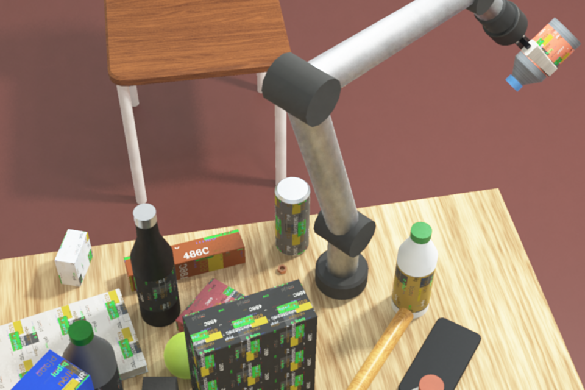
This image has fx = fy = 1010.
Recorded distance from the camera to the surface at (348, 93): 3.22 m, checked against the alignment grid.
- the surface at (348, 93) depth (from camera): 3.22 m
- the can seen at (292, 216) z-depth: 1.62 m
